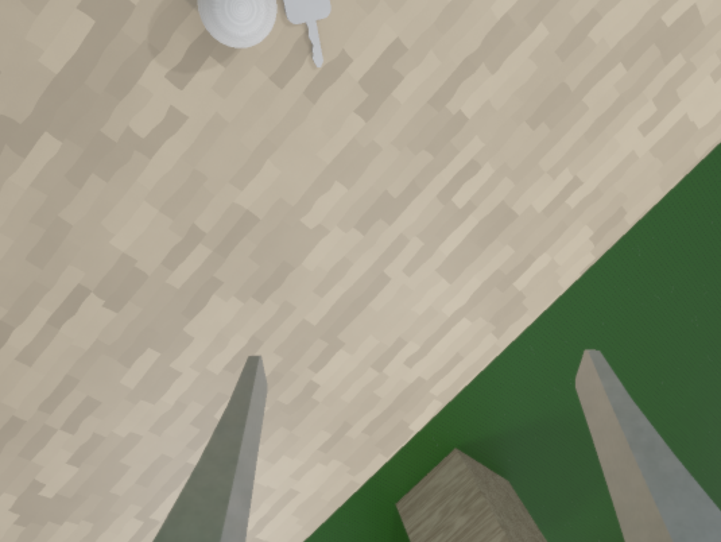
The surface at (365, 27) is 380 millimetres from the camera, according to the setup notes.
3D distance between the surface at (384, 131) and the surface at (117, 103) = 176 millimetres.
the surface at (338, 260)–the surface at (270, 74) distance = 146 millimetres.
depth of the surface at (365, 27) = 380 millimetres.
